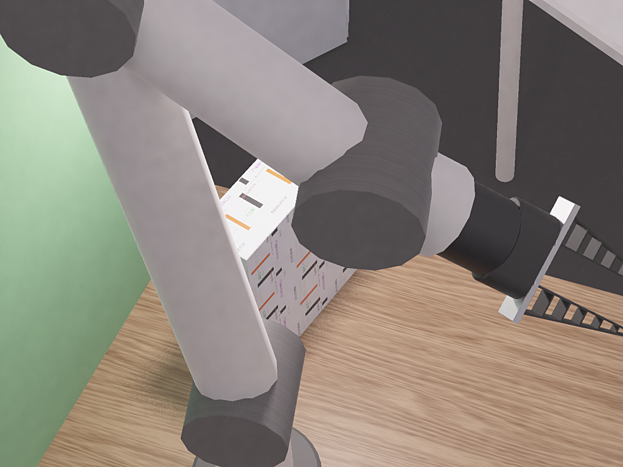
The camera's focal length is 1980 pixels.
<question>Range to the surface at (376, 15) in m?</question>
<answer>3.19 meters.</answer>
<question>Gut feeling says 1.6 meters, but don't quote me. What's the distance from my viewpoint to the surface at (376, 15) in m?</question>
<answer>3.19 meters.</answer>
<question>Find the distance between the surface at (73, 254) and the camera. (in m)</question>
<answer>1.83 meters.</answer>
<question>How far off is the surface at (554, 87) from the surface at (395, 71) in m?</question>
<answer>0.25 meters.</answer>
